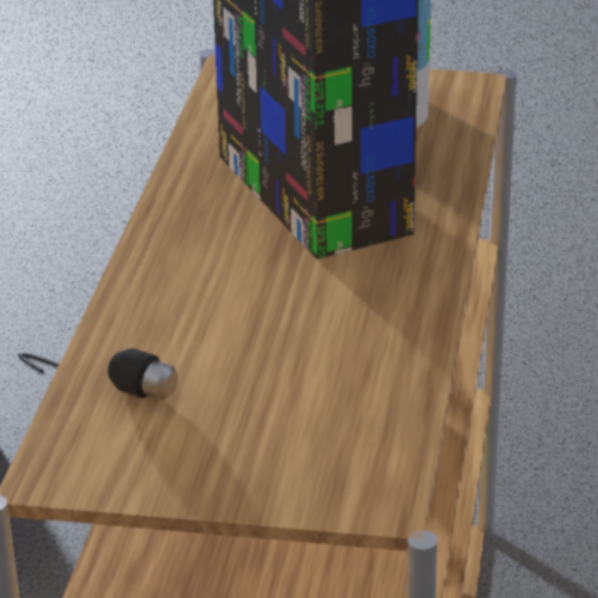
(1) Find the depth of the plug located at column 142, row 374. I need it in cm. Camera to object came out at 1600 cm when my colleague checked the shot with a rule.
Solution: Roughly 100.4 cm. The 1600 cm figure must have the wrong number or unit.
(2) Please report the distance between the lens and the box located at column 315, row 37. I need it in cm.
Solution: 105.6 cm
